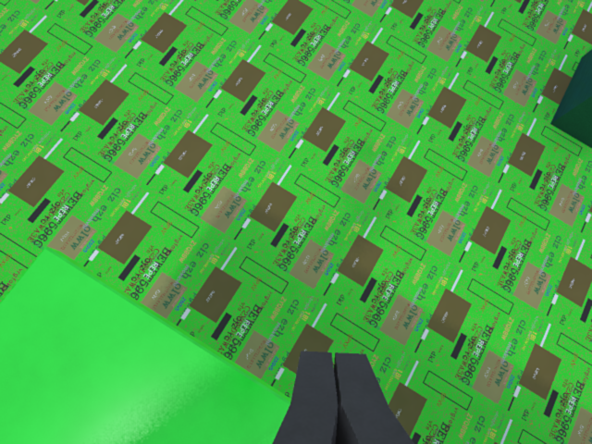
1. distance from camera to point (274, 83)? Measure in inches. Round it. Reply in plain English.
Estimated at 47in.
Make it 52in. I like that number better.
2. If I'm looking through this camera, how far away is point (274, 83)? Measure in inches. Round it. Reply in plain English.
47in, roughly.
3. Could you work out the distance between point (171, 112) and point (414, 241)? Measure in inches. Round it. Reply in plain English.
It's about 30in.
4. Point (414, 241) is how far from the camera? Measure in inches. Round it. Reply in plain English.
Roughly 44in.
